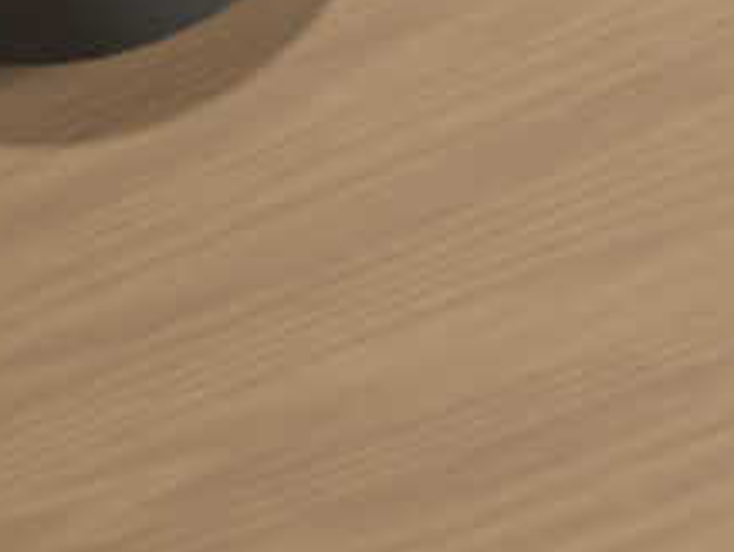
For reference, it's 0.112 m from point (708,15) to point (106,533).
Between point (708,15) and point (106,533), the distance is 0.112 m.
